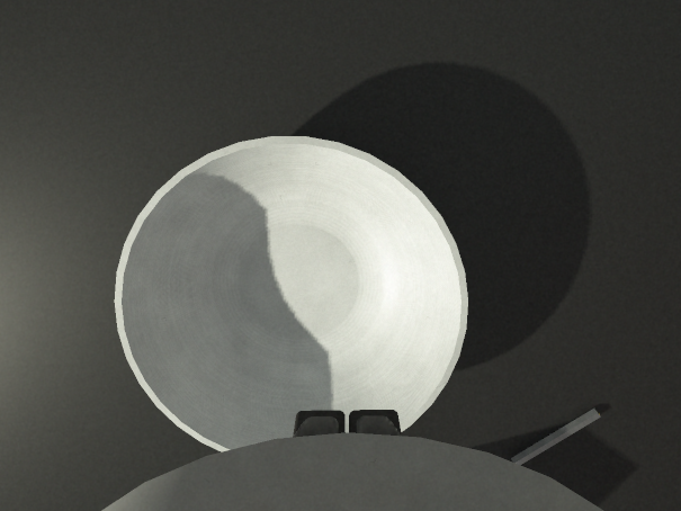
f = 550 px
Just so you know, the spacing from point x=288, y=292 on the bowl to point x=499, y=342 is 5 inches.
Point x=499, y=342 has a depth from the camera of 13 inches.
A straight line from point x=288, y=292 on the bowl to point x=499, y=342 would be 5 inches long.
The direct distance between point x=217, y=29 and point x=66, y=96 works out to 3 inches.
